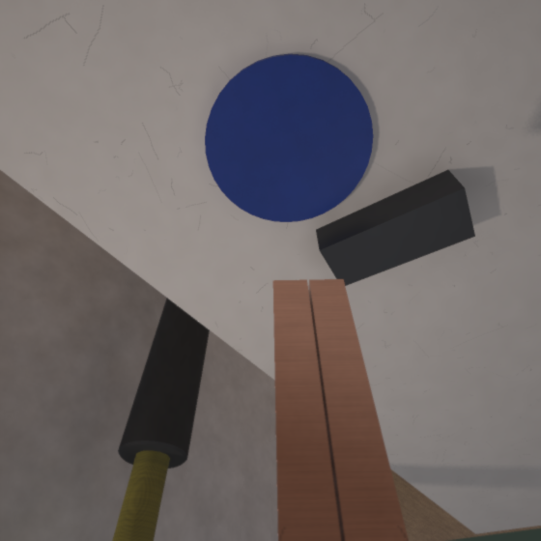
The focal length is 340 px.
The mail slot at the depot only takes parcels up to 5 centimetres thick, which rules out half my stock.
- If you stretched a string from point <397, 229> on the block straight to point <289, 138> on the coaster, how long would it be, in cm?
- approximately 8.4 centimetres
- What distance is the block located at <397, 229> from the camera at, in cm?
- approximately 20.8 centimetres
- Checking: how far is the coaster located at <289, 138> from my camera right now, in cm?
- approximately 19.1 centimetres
